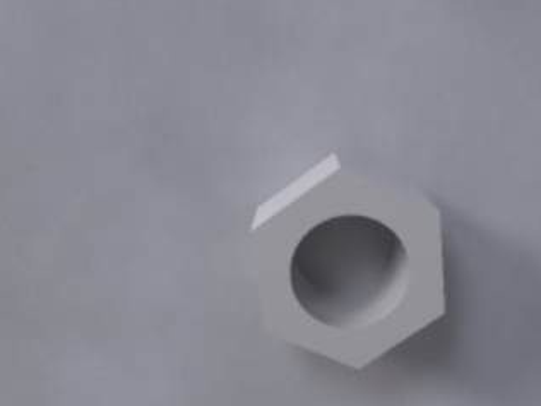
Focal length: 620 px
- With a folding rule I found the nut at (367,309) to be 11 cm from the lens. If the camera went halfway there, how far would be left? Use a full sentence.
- Going by the figure you gave, it's 5.5 cm.
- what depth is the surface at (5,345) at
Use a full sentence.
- The surface at (5,345) sits 12.6 cm from the camera.
